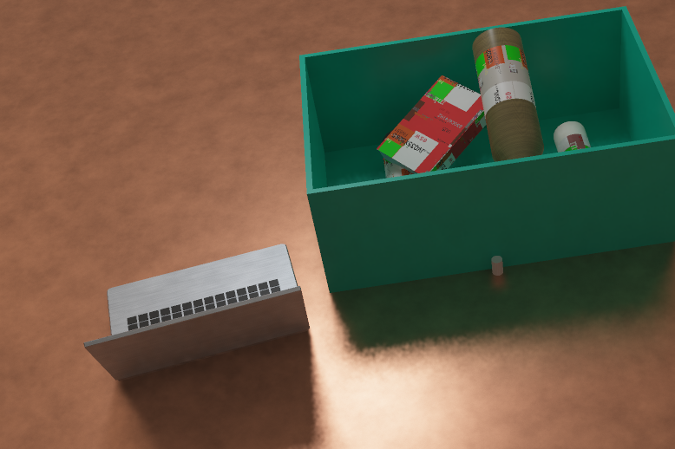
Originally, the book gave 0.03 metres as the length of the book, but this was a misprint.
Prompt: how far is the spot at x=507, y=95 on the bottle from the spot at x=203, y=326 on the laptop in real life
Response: 0.64 metres

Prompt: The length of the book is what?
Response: 0.19 metres

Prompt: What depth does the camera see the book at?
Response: 2 metres

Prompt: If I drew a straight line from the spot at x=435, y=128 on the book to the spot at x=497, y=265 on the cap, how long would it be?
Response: 0.29 metres

